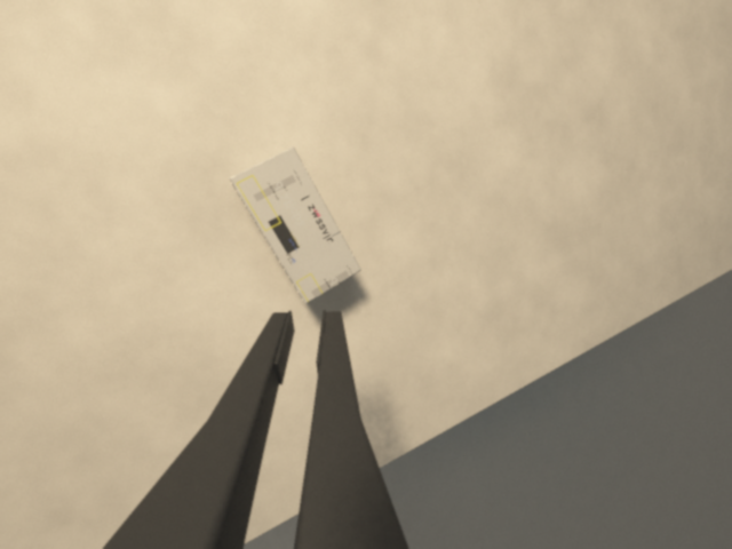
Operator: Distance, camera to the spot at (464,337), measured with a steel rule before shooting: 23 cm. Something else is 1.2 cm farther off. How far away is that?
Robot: 24.2 cm
